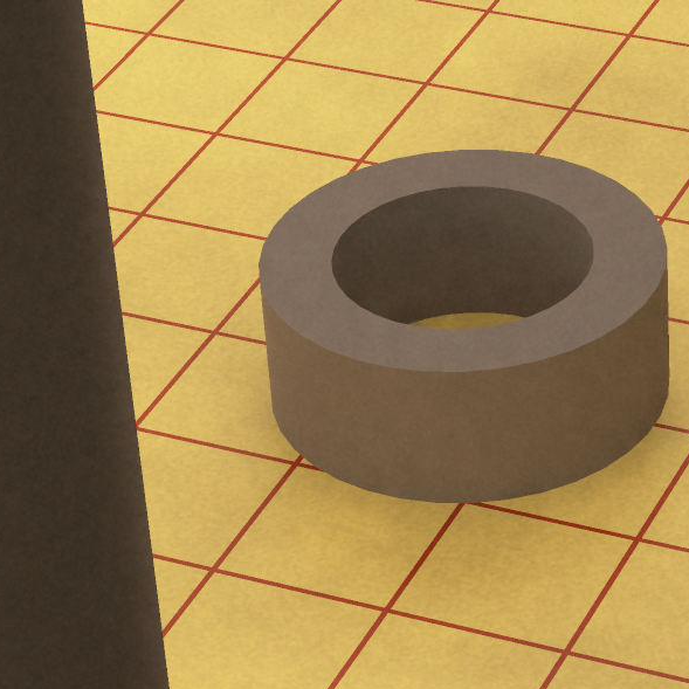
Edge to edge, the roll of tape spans 4.8 cm.
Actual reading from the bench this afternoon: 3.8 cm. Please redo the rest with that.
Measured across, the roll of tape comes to 3.8 cm.
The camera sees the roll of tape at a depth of 32.4 cm.
